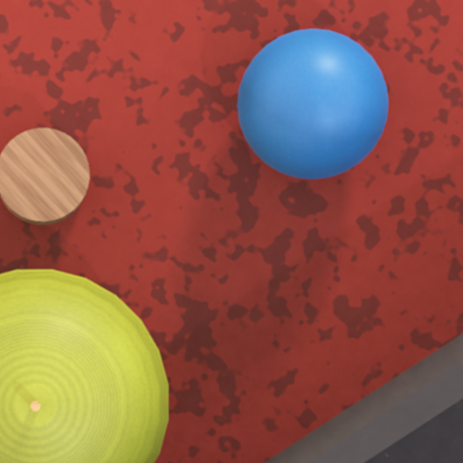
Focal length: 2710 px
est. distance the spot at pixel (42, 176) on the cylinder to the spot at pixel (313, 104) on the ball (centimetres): 7.9
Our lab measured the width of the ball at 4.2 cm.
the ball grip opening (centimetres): 4.2
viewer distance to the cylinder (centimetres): 76.5
